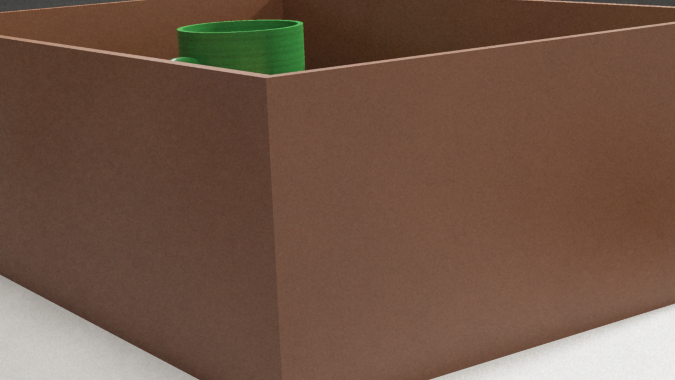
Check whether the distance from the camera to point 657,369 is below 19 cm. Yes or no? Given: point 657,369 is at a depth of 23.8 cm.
No.
